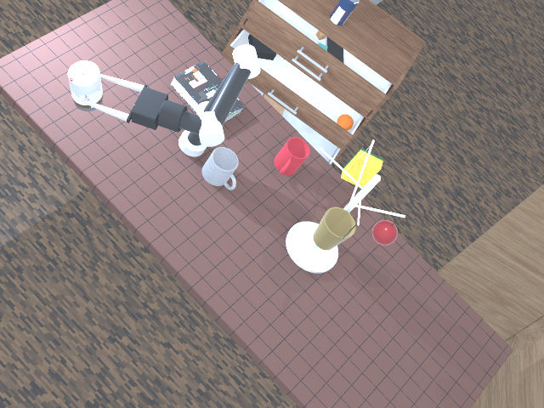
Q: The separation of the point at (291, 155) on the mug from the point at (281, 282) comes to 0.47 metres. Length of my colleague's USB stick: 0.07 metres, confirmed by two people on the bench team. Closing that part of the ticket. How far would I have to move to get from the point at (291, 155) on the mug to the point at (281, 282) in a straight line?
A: 0.47 metres.
